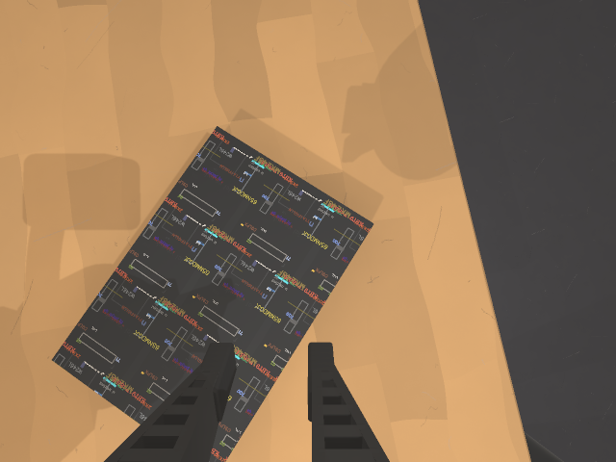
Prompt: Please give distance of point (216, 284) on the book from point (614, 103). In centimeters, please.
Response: 140cm

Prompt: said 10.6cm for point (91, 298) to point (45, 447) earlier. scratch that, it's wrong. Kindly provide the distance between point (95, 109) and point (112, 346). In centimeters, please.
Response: 17.7cm

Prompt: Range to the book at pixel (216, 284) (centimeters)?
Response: 20.2cm

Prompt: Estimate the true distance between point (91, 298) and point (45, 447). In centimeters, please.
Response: 10.1cm

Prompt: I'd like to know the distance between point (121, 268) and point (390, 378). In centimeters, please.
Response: 19.1cm

